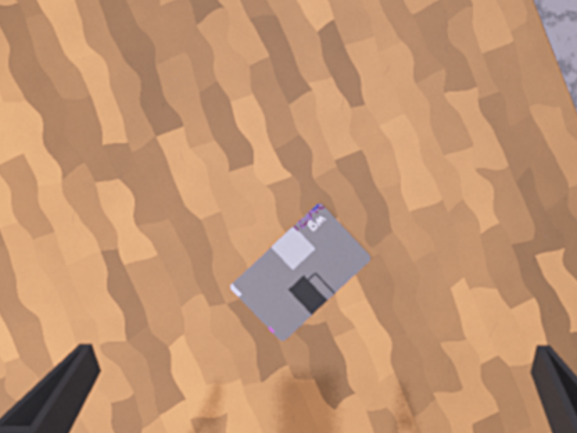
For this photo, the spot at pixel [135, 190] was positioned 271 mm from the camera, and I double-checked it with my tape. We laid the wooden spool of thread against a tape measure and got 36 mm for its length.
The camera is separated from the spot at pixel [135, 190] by 271 mm.
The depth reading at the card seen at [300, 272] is 265 mm.
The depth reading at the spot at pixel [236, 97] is 268 mm.
